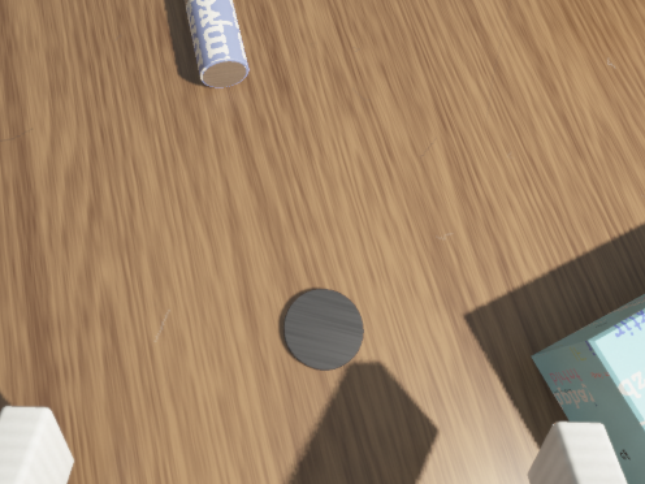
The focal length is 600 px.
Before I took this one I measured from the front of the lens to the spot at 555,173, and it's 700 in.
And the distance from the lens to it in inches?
Roughly 7.2 in. The 700 in figure must have the wrong number or unit.
